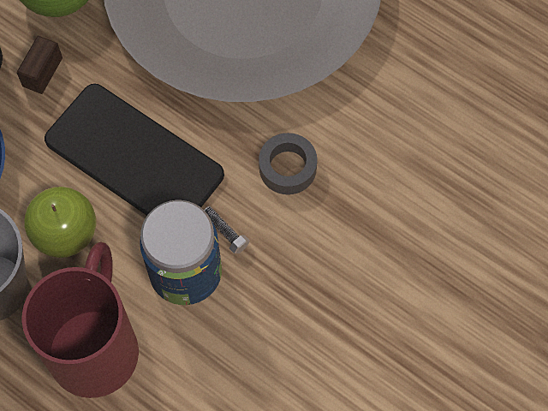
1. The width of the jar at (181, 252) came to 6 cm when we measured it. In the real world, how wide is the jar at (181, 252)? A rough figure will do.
6 cm
